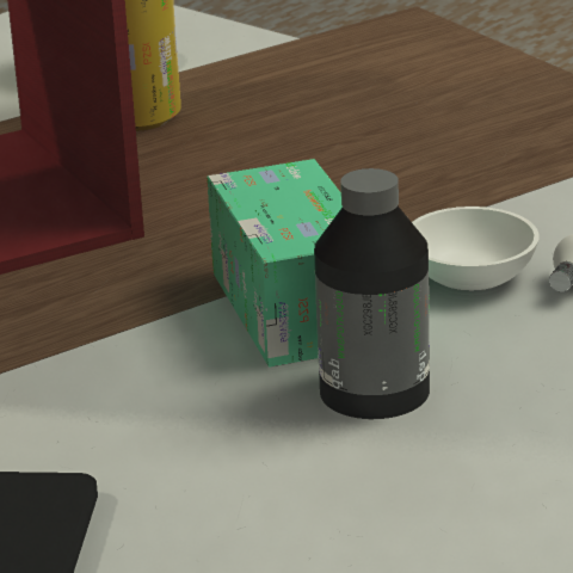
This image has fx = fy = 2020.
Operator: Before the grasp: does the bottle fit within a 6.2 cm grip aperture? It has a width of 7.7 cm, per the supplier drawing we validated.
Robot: Nope
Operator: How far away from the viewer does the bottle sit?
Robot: Roughly 136.5 cm
